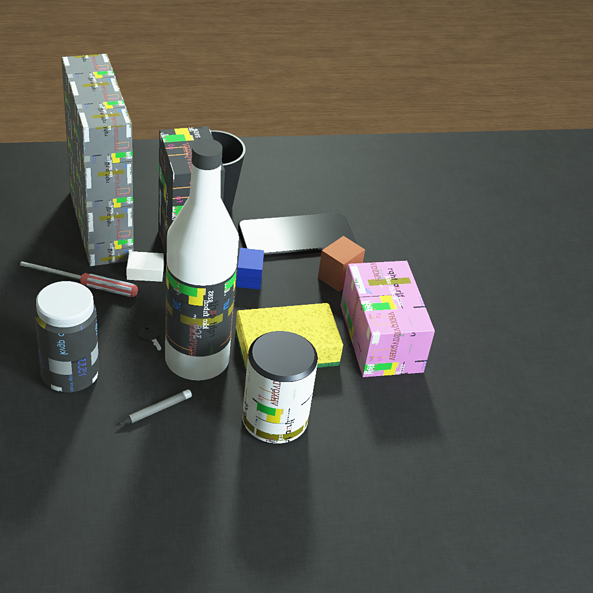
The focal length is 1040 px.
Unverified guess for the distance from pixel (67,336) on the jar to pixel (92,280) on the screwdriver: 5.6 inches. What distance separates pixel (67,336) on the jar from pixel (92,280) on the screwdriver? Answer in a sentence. The 3D distance between pixel (67,336) on the jar and pixel (92,280) on the screwdriver comes to 7.6 inches.
